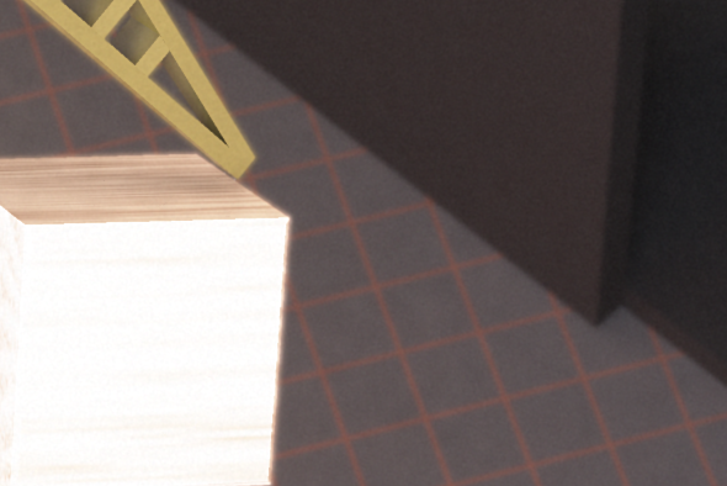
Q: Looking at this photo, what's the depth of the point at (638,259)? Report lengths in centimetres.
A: The camera is 200.4cm from the point at (638,259).
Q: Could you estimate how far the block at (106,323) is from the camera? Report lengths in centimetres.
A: 72.3cm.
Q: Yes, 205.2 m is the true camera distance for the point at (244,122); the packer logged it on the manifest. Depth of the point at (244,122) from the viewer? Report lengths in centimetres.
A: About 205.2cm, going by the photo. Is 205.2 m a typo?
